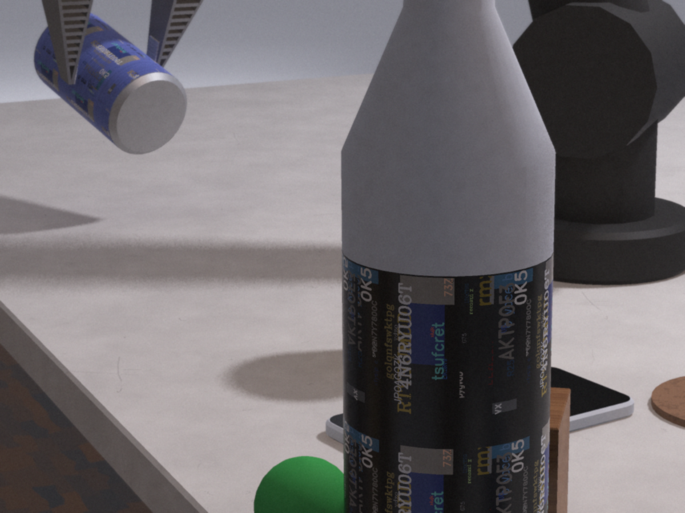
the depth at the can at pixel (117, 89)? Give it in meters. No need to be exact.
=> 1.26 m
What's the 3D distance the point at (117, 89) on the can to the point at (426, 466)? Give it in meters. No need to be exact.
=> 0.7 m
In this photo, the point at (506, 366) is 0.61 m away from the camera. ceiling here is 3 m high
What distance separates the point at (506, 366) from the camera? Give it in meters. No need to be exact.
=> 0.61 m
